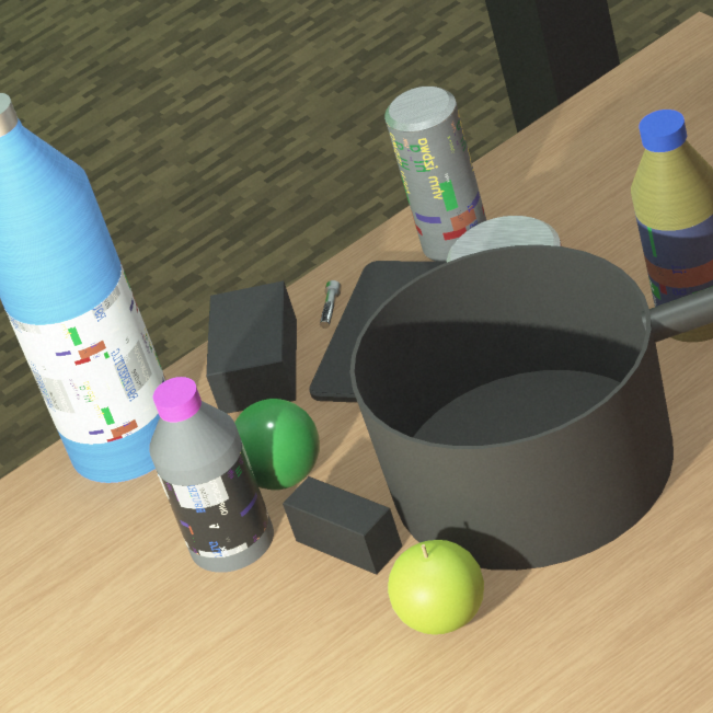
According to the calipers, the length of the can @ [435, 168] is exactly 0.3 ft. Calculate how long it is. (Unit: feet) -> 0.3 ft.
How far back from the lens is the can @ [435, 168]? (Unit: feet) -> 4.6 ft.
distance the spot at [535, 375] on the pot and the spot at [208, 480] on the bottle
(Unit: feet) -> 0.7 ft.
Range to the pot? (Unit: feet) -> 4.5 ft.
